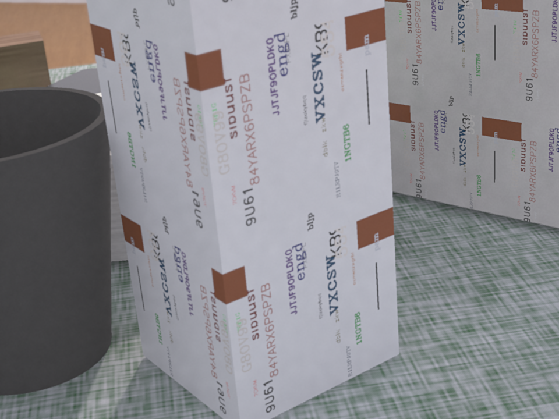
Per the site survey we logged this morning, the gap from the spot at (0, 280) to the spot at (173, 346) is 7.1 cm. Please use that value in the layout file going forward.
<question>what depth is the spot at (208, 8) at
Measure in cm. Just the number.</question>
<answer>30.5</answer>
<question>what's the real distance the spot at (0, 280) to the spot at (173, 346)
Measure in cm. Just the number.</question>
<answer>7.1</answer>
